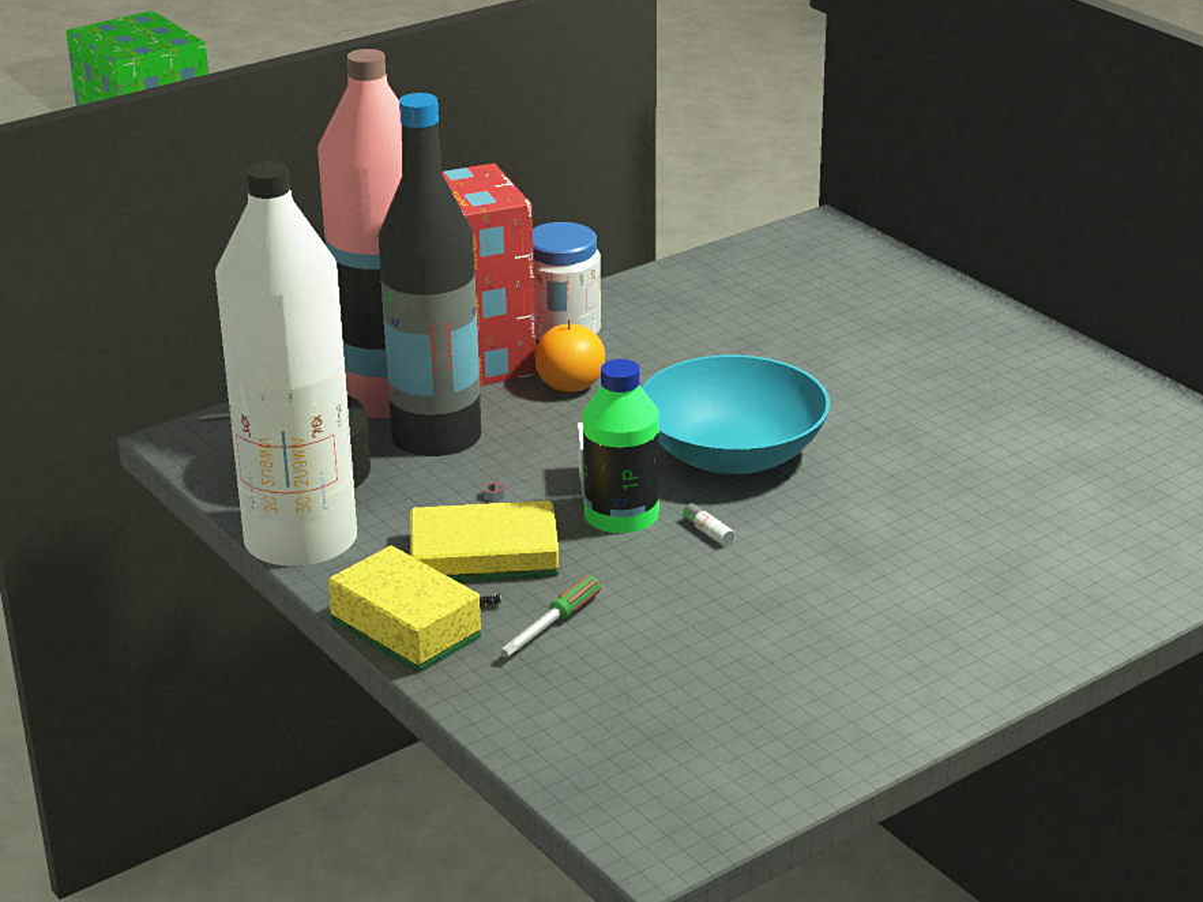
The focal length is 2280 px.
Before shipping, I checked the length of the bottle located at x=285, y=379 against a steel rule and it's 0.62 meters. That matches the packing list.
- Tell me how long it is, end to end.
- 0.62 meters
